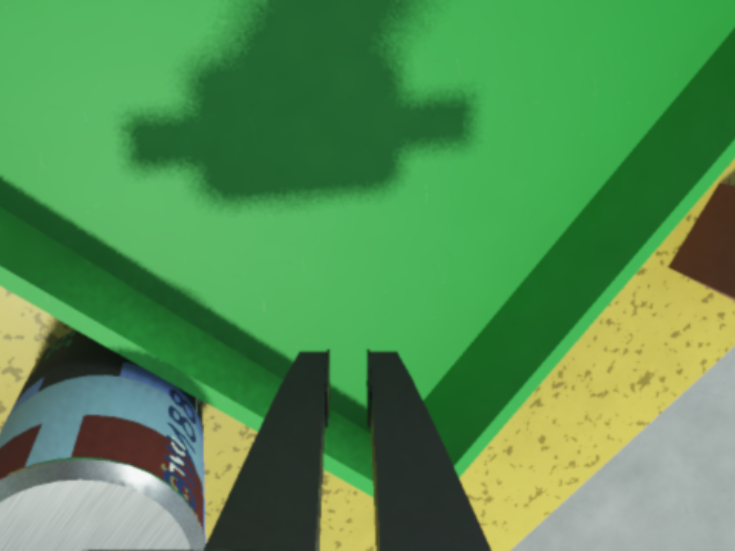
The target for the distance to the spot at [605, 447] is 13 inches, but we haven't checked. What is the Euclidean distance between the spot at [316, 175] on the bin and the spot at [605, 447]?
8.8 inches
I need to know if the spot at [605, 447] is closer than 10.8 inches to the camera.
no
